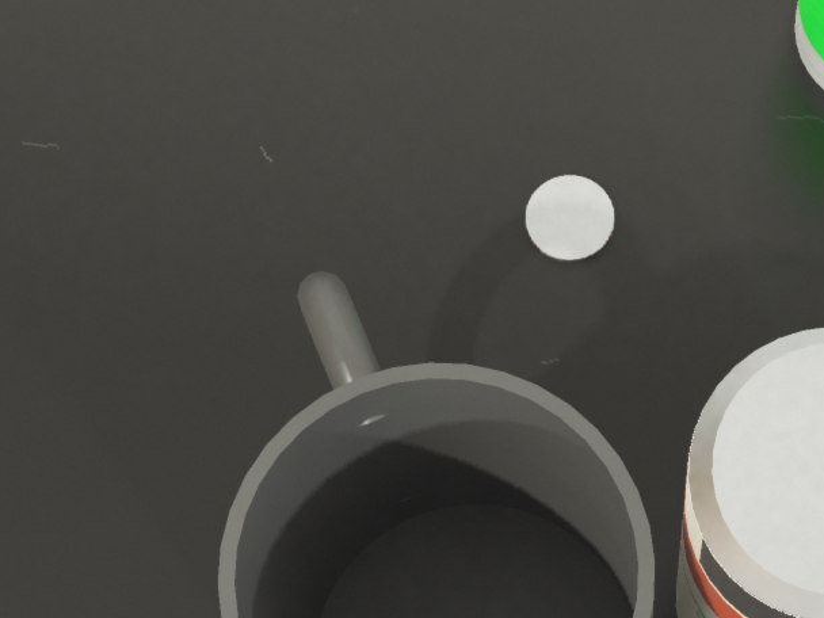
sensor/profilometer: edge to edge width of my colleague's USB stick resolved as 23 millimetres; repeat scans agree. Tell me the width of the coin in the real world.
21 millimetres
